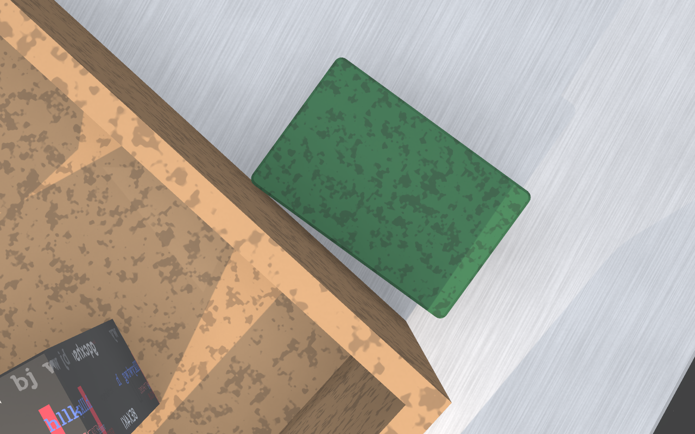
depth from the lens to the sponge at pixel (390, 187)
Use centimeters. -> 35.9
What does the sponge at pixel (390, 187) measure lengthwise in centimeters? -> 8.5
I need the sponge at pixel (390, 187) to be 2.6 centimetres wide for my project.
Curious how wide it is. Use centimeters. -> 5.5
